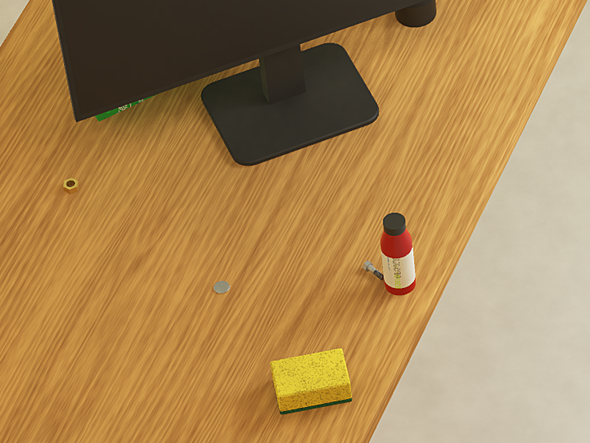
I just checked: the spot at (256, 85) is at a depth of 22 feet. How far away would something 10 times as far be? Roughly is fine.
220 feet
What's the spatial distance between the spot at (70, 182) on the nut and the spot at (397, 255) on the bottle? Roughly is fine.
roughly 2 feet
